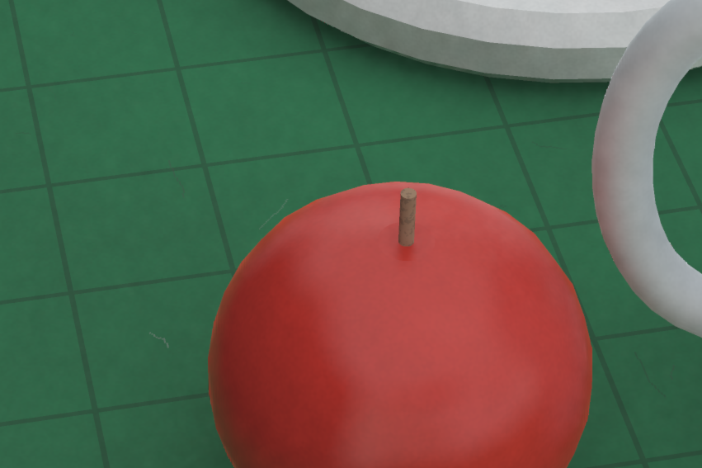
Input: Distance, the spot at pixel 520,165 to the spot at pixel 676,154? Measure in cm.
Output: About 3.2 cm.
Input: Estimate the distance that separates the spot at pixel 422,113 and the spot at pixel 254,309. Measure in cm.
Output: About 12.2 cm.
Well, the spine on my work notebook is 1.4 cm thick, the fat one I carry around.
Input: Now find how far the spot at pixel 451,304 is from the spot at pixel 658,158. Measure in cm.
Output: About 12.5 cm.
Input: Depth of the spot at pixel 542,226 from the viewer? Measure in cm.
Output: About 49.7 cm.
